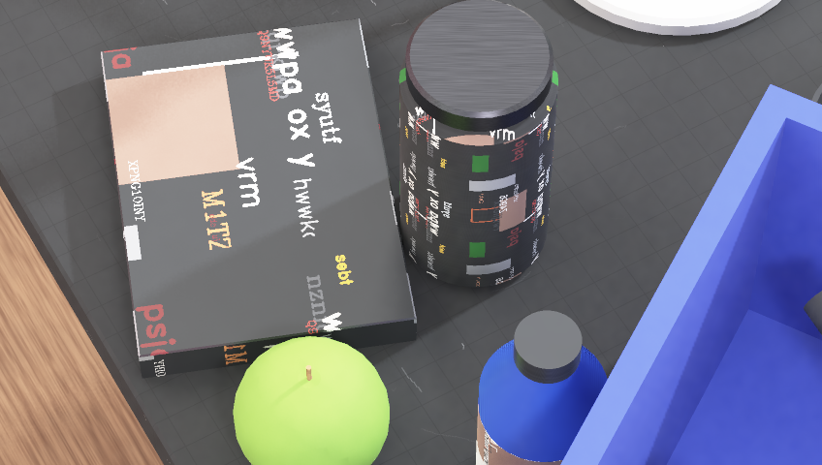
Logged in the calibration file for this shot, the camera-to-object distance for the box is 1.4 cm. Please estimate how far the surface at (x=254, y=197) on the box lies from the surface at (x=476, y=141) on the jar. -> approximately 0.16 metres
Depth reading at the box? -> 1.4 cm can't be right. It looks like about 1.4 metres.
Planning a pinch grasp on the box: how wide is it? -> approximately 0.14 metres
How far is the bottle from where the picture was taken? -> approximately 1.22 metres
